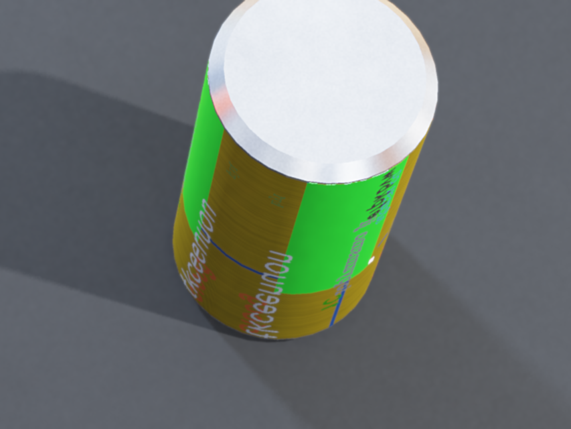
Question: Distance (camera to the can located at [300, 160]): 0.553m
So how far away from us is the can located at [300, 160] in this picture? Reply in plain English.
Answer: I'll go with the given 0.553m.

